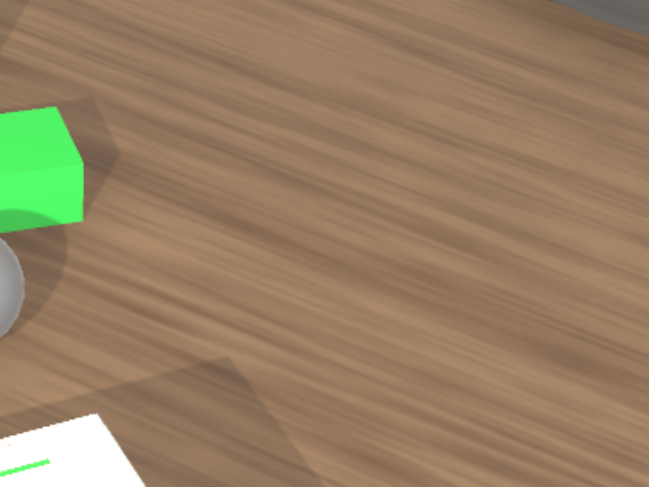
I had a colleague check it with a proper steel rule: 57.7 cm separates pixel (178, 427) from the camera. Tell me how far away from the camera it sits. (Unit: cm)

57.7

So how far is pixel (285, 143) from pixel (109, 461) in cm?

21

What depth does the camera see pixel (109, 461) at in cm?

48.3

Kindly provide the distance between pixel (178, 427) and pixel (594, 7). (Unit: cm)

22.1

